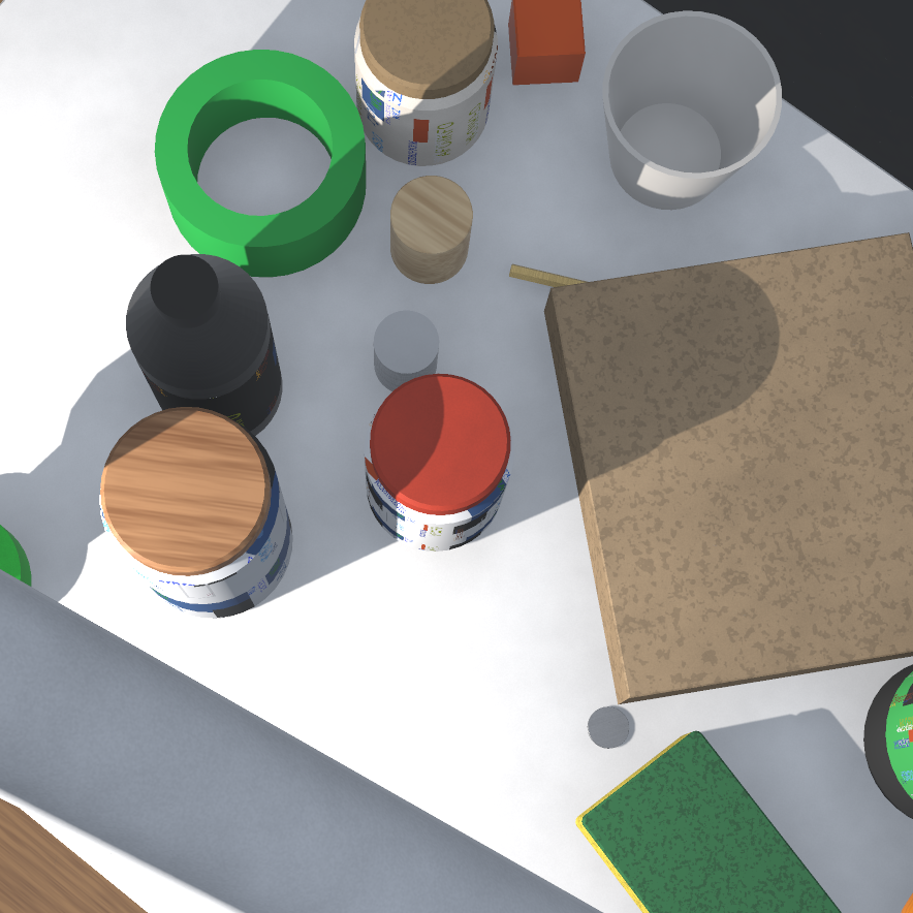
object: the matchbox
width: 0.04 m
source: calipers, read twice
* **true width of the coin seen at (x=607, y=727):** 0.02 m
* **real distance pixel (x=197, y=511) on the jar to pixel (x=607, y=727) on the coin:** 0.26 m
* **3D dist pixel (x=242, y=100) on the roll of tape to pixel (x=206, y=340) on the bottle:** 0.2 m
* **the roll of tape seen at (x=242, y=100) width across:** 0.11 m
